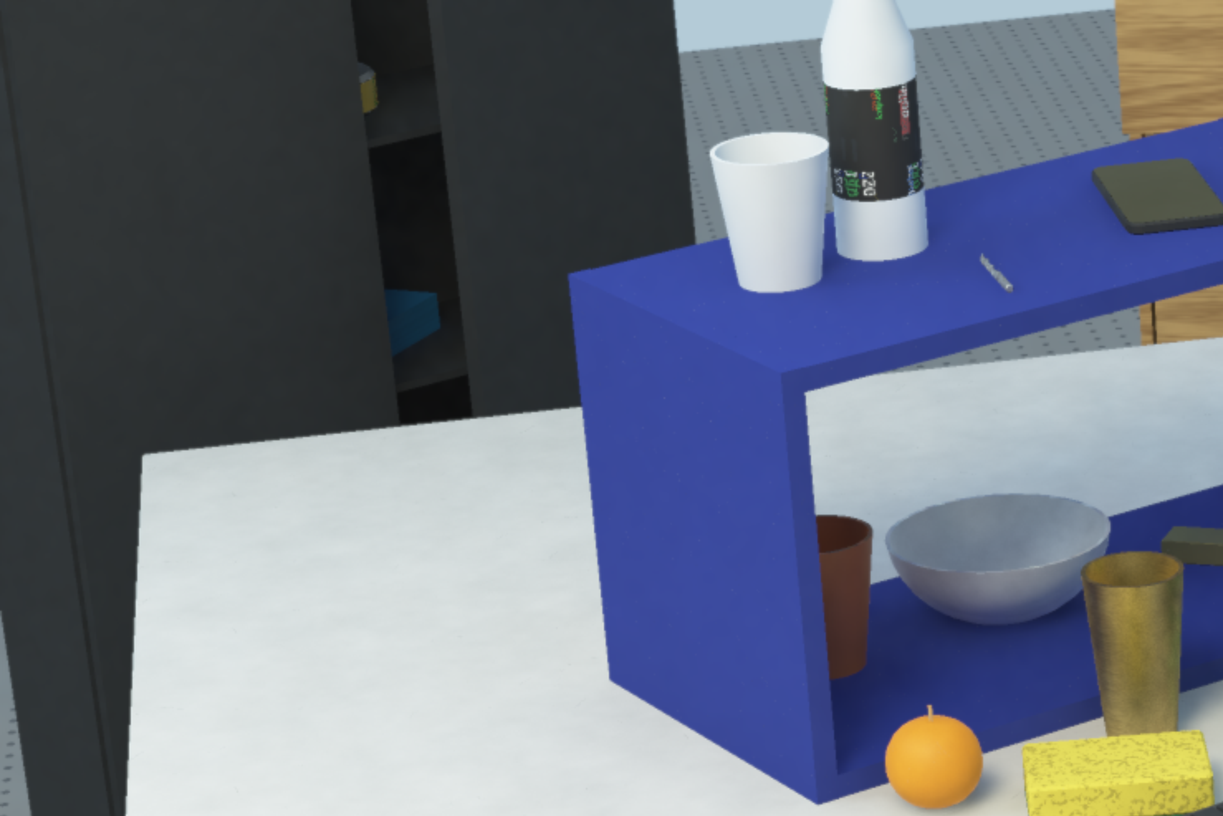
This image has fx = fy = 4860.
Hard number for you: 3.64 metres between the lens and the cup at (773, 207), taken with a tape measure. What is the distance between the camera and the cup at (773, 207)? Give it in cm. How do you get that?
Distance = 364.0 cm (from the question)
So the depth is 364.0 cm.
